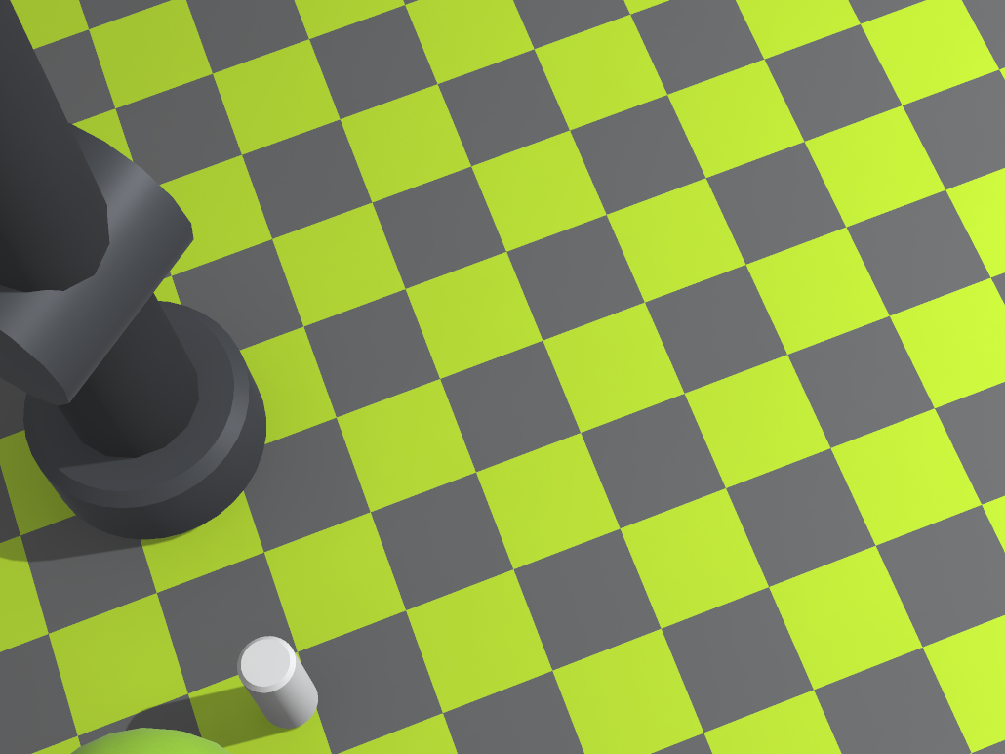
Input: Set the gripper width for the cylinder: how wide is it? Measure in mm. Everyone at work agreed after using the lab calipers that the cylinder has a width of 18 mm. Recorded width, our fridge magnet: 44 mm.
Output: 18 mm
